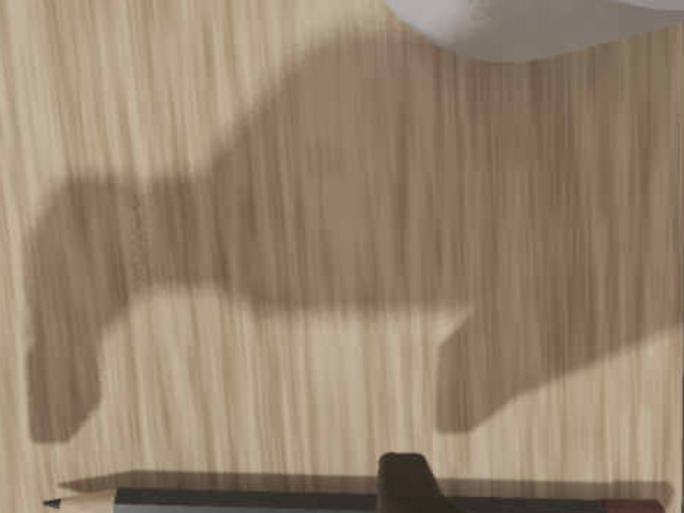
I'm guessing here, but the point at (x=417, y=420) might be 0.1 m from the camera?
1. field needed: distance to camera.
Close to 0.184 m.
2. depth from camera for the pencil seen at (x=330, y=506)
0.179 m or so.
